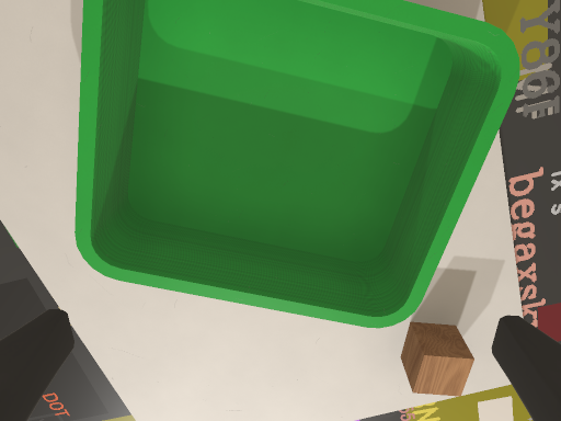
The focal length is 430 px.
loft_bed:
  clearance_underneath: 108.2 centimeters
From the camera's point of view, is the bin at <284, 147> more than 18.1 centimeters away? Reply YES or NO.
YES
